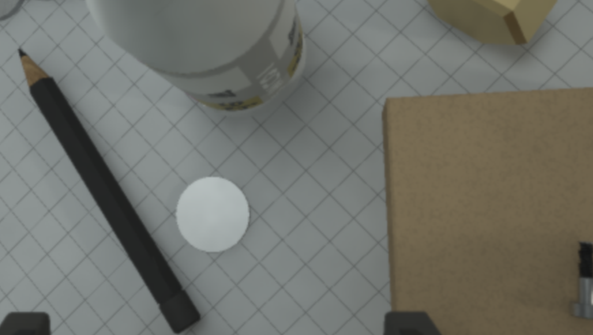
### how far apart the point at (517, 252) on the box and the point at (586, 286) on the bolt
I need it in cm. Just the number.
1.7

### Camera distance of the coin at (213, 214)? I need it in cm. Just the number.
20.3

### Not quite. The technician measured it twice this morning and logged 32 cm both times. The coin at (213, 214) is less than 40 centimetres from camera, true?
yep

